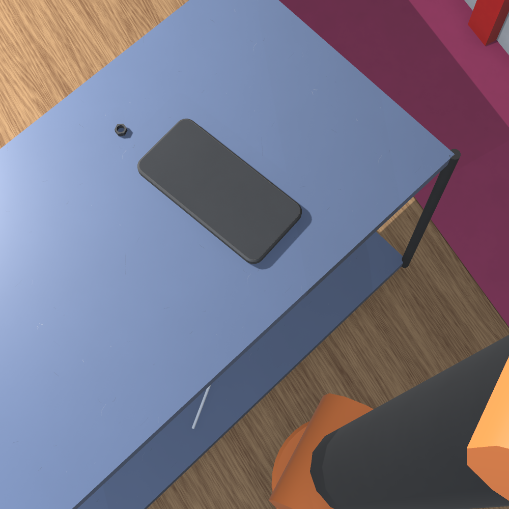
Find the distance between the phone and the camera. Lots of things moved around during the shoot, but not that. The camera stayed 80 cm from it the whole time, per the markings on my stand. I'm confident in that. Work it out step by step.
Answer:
Distance from the camera: about 80.0 cm, as given
Answer: 80.0 cm
